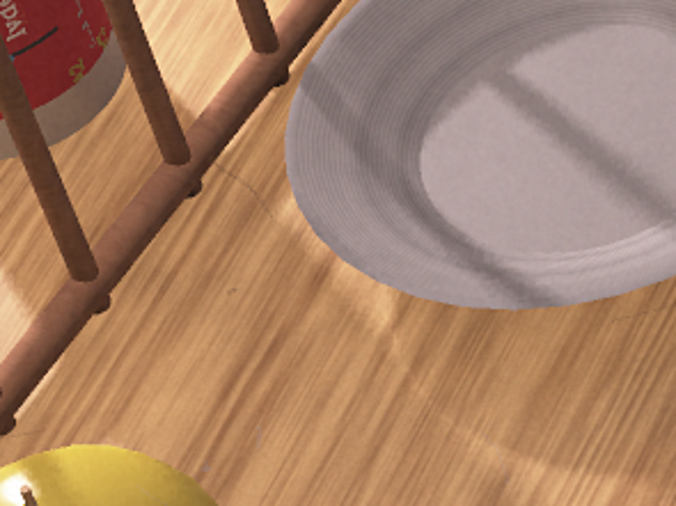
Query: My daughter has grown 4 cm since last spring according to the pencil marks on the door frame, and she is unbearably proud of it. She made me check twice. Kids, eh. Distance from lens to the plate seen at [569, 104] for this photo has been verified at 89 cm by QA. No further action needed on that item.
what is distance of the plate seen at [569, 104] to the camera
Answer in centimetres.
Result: Based on your figure, 89 cm.
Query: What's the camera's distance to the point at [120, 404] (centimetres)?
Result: Depth: 86 cm.
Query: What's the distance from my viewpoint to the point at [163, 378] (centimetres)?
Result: The camera is 87 cm from the point at [163, 378].
